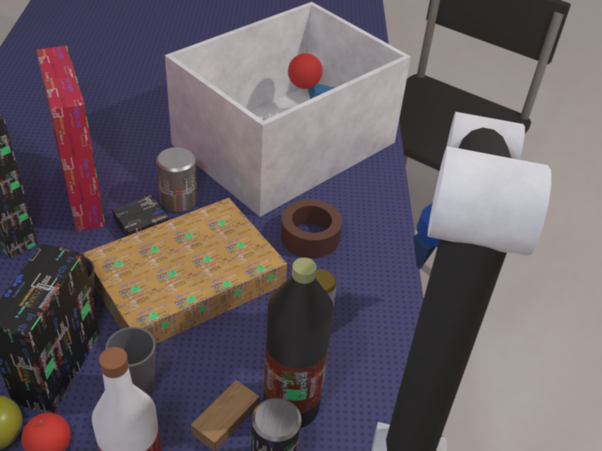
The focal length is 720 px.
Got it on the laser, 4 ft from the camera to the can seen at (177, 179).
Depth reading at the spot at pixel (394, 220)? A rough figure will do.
4 ft
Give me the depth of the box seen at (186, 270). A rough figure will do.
4 ft
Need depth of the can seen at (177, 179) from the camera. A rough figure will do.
4 ft
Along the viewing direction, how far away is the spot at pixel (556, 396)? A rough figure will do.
6 ft
